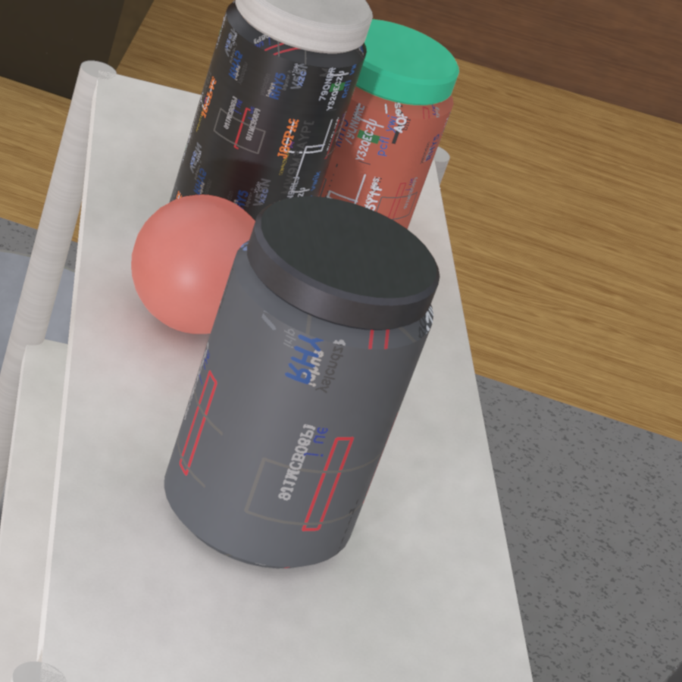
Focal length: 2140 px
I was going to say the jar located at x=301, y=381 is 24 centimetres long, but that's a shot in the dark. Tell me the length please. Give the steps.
Distance from the camera ≈ 86.5 cm
Edge pixels: (243, 562), (361, 206)
Size in pixels = √((361 - 243)² + (562 - 206)²) = 375 px
Physical size = distance from the camera · size in pixels / focal length = 86.5 · 375 / 2140 = 15.2 cm
